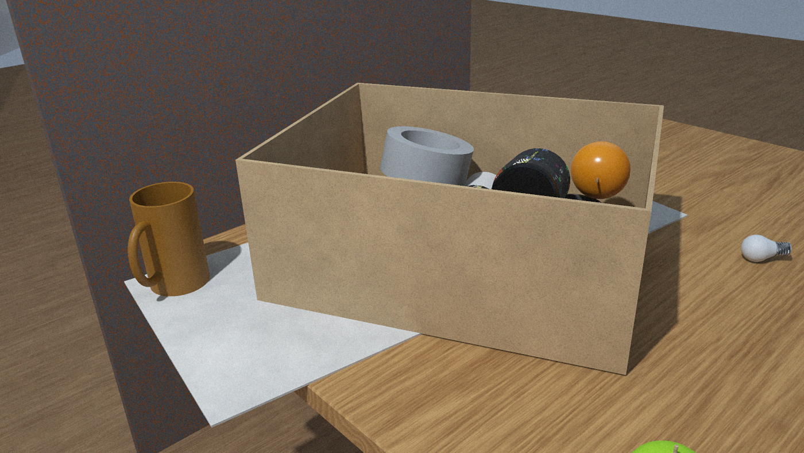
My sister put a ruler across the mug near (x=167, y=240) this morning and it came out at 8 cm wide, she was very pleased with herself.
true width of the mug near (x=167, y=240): 8 cm
